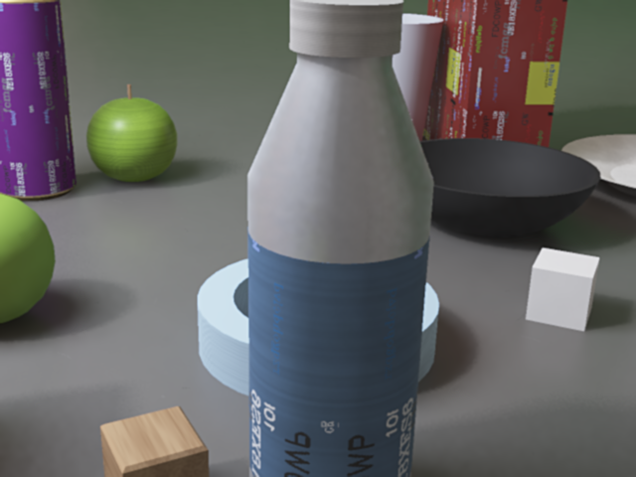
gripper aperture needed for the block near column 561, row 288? 2.9cm.
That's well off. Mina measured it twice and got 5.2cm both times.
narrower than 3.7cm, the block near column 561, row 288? No.
